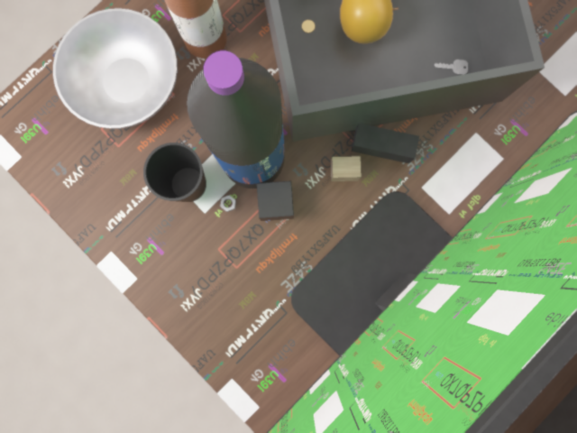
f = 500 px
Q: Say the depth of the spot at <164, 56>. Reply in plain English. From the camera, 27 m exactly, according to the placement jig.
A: About 27.3 in, going by the photo. Is 27 m a typo?
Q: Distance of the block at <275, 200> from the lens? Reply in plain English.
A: Depth: 25.4 in.
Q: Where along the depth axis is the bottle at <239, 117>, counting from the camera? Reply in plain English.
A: 17 in from the camera.
